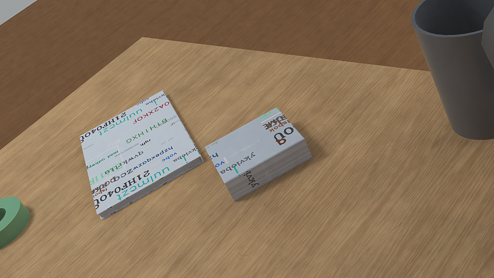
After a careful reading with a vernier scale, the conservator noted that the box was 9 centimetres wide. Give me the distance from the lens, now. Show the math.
Real span = 9.0 cm (from the question)
Edge pixels: (219, 174), (297, 130)
Apparent span = sqrt((297 - 219)**2 + (174 - 130)**2) = 90 px
Focal length ~ 560 px
Depth = focal length * real span / apparent span = 560 * 9.0 / 90 = 56.0 cm
